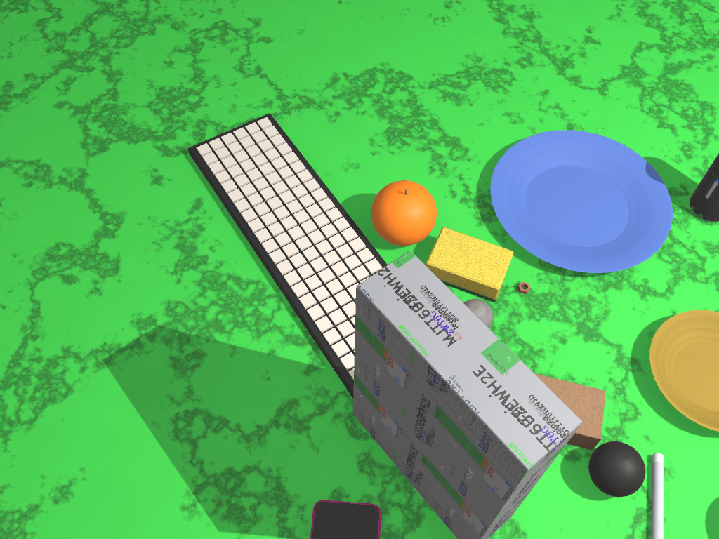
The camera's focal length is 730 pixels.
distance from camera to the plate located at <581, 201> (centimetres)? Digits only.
99.4
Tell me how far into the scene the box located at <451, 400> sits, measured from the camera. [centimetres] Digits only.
56.1
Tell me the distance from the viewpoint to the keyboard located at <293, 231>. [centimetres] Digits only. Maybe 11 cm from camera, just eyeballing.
94.4
